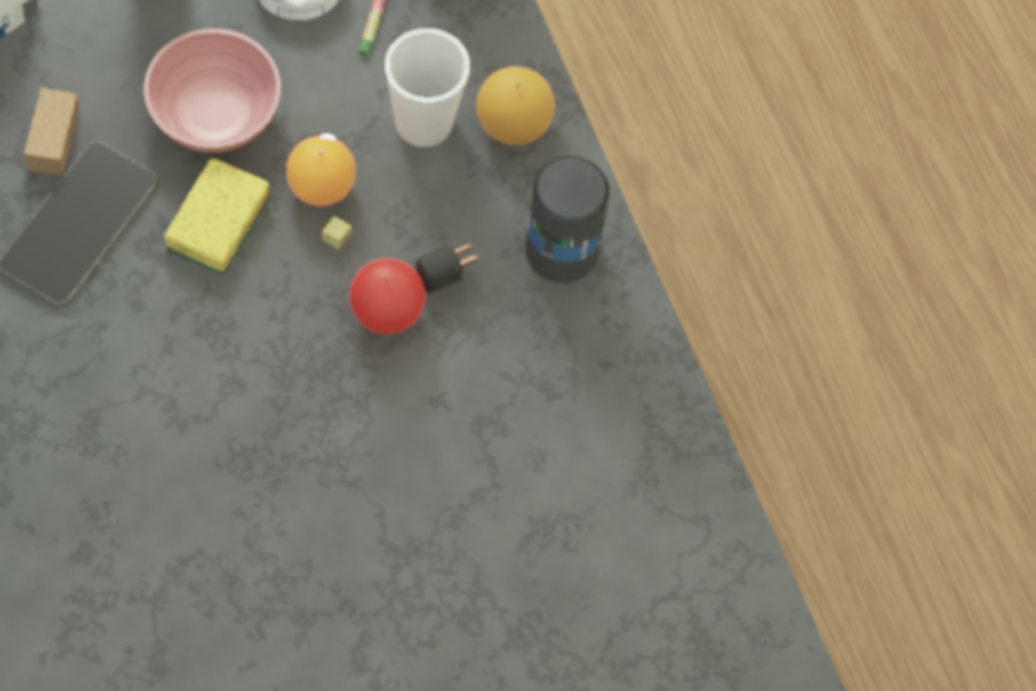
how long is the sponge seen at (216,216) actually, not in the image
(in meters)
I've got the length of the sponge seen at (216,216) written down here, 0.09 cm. Roughly 0.09 m. The 0.09 cm figure must have the wrong number or unit.
